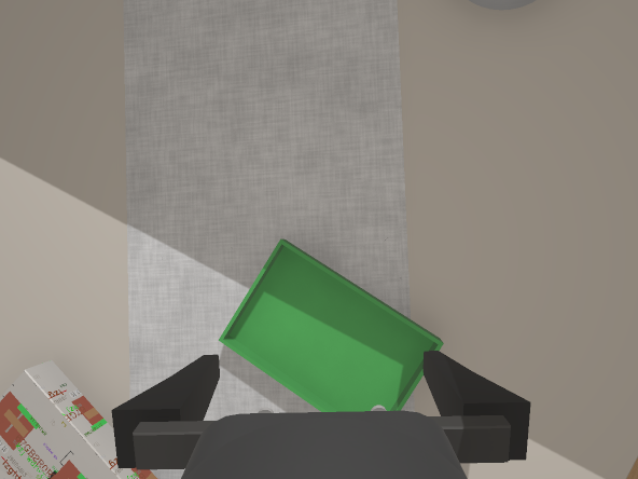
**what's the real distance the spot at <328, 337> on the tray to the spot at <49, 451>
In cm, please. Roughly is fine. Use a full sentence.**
The straight-line distance between the spot at <328, 337> on the tray and the spot at <49, 451> is 24 cm.

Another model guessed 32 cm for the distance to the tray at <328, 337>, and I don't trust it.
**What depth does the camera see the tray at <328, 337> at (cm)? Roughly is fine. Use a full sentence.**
The camera is separated from the tray at <328, 337> by 30 cm.

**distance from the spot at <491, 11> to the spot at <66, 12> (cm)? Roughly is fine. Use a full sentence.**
In the real scene, the spot at <491, 11> and the spot at <66, 12> are separated by 37 cm, point to point.

